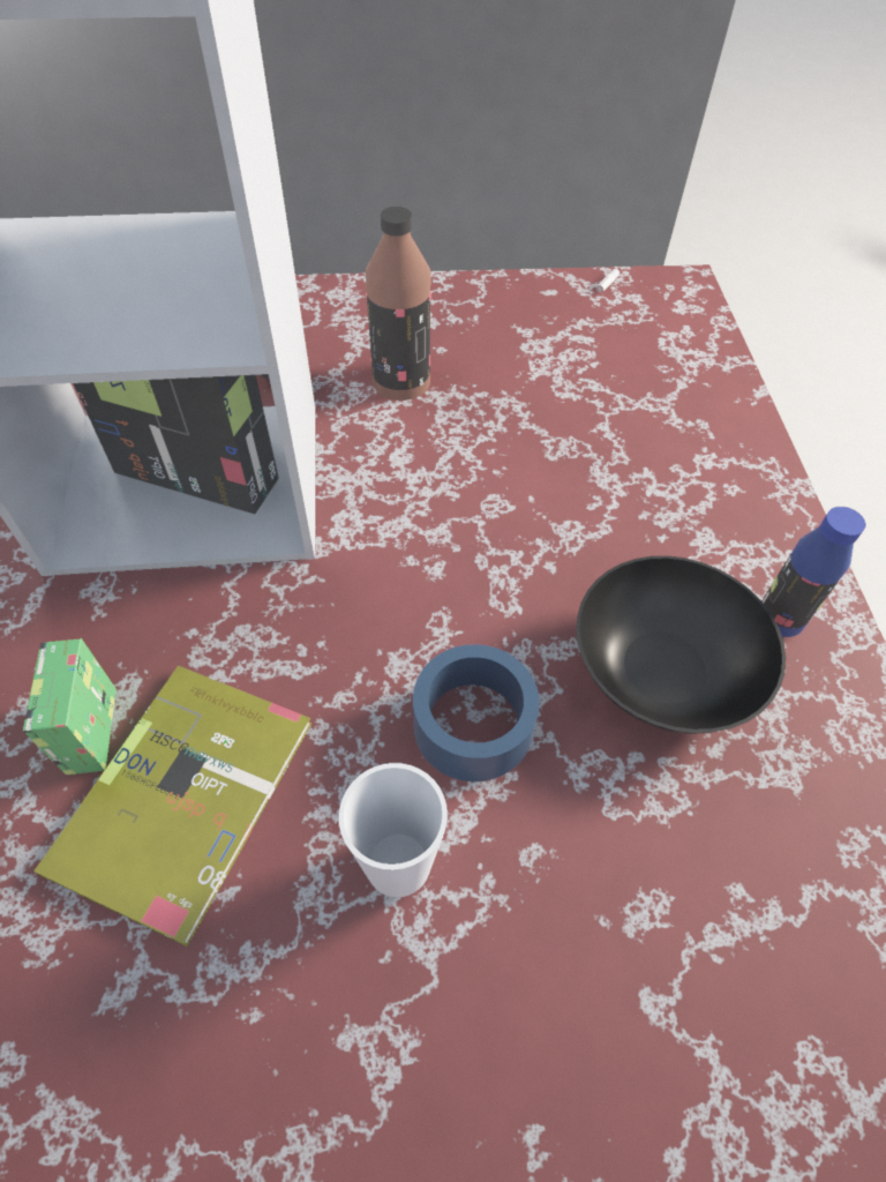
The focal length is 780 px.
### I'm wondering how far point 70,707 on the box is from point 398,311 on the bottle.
around 48.8 cm

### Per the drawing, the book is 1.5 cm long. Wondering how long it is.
I think there's been a mix-up: it looks like 18.7 cm, not 1.5 cm.

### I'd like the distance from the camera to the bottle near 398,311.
around 79.3 cm

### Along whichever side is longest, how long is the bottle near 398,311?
around 20.3 cm

